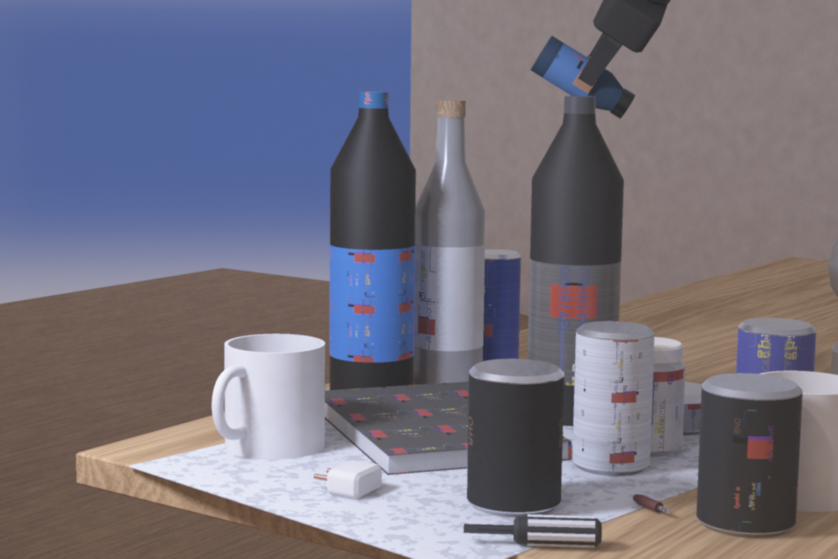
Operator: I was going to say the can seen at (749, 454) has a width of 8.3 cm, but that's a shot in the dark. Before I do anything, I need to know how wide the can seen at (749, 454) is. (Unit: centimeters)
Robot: 7.3 cm.
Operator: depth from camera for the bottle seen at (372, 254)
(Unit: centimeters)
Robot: 150.6 cm.
